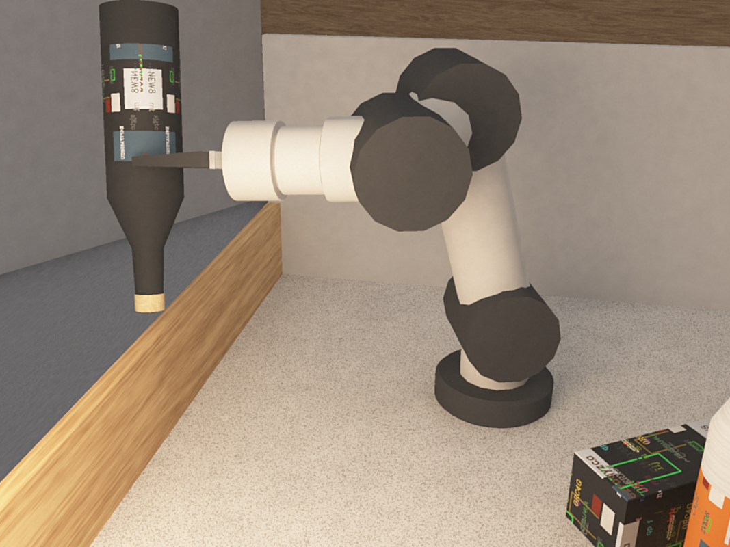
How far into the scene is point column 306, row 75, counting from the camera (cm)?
117.4
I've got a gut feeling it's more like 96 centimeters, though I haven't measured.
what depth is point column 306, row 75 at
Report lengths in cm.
117.4
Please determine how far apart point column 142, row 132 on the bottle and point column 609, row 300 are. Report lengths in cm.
76.8
